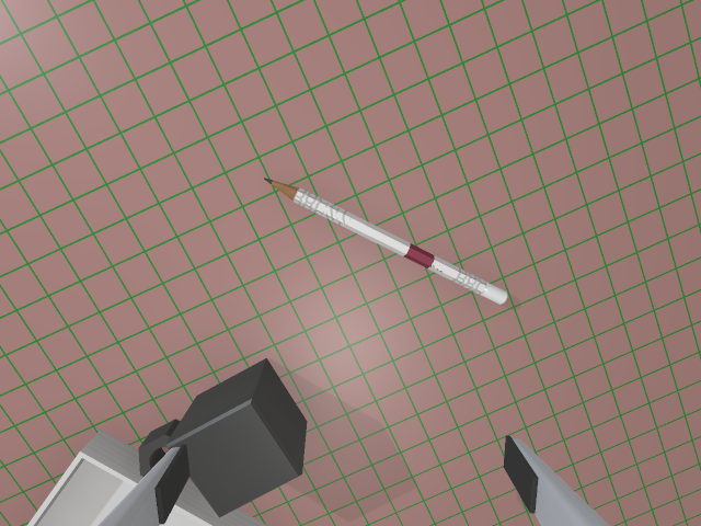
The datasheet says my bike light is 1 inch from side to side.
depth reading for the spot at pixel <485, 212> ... 7.5 inches
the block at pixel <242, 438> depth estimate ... 6.3 inches
